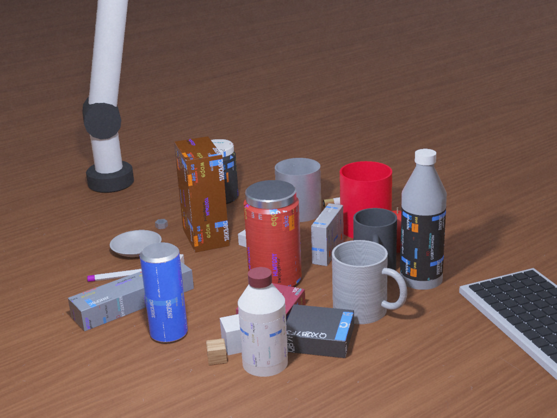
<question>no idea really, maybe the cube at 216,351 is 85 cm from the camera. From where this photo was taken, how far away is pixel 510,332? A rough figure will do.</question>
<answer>112 cm</answer>
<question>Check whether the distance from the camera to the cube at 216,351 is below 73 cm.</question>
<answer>no</answer>
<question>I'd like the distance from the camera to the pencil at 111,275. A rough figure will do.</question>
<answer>131 cm</answer>
